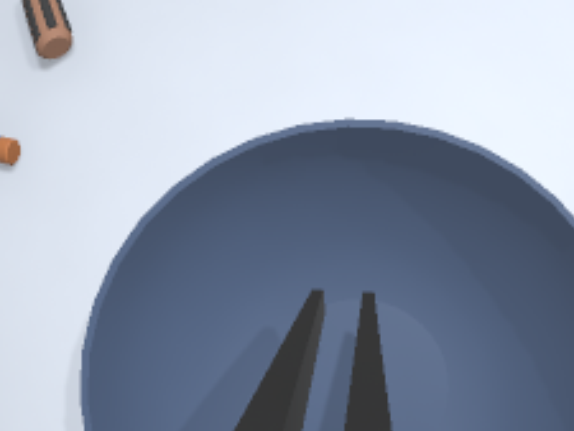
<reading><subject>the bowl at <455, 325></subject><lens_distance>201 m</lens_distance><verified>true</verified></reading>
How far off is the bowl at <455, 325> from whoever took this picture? I think there's been a mix-up: it looks like 201 mm, not 201 m.
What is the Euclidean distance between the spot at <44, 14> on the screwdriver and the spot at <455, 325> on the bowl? 262 mm
